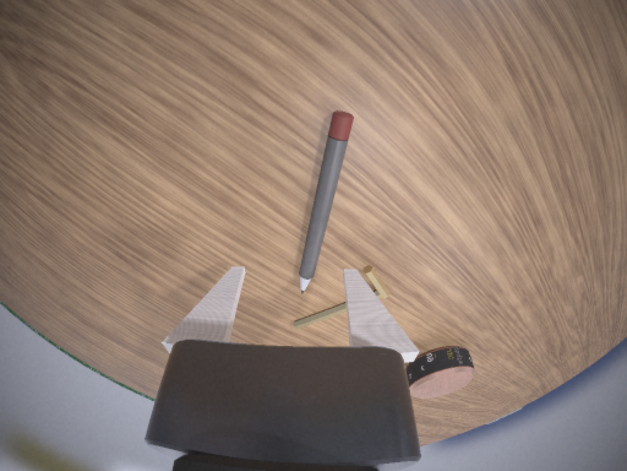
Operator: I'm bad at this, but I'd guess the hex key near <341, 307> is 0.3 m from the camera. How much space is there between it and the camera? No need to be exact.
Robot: 0.22 m
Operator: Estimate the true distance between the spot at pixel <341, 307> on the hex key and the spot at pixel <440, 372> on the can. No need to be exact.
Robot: 0.15 m
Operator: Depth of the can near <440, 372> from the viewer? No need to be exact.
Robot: 0.25 m
